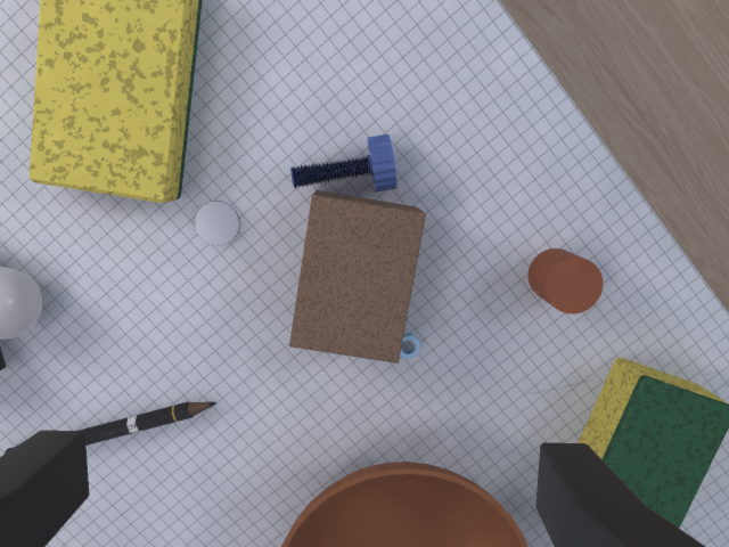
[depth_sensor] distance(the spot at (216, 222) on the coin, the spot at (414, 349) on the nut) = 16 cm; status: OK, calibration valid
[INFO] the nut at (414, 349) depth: 43 cm
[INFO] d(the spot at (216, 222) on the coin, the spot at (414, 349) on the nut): 16 cm
